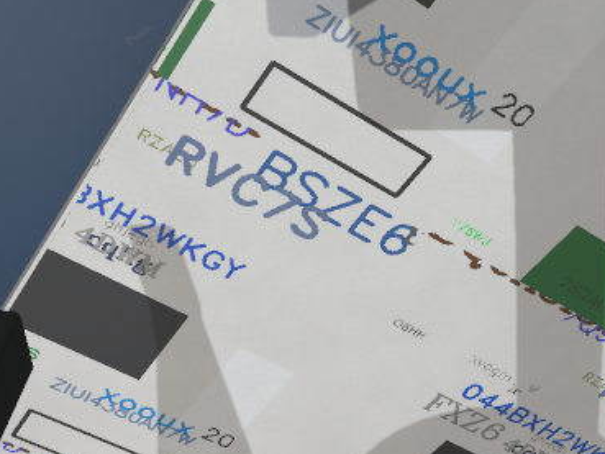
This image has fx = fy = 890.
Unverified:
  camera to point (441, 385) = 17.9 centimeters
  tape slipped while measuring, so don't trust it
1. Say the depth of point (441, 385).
22 centimeters.
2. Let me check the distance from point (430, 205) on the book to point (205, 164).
4.8 centimeters.
